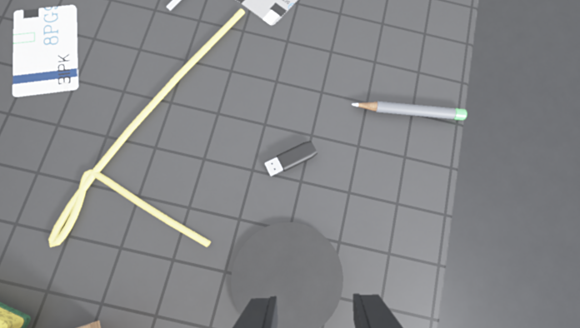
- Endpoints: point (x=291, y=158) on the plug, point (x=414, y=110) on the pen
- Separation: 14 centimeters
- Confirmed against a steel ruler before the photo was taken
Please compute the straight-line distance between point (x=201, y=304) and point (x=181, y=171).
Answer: 12.8 centimeters
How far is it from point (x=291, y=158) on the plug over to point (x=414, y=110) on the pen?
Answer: 14 centimeters
